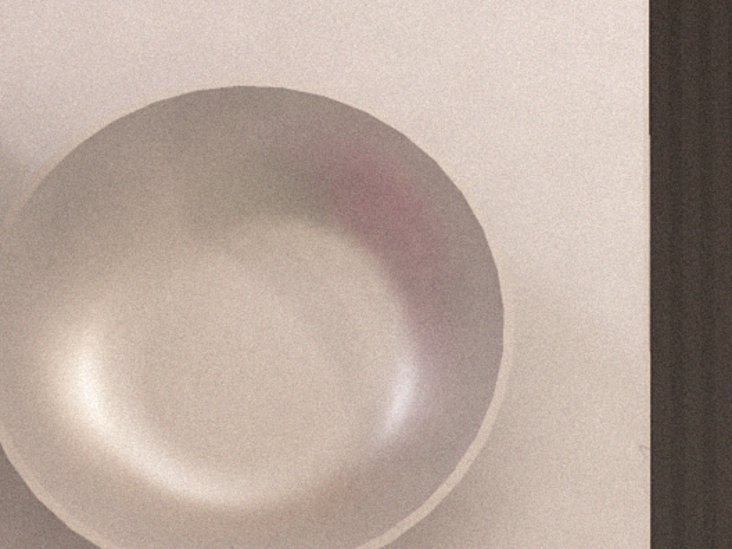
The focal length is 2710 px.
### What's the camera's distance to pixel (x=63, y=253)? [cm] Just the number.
80.4

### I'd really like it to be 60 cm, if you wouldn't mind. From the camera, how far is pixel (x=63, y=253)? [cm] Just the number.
80.4

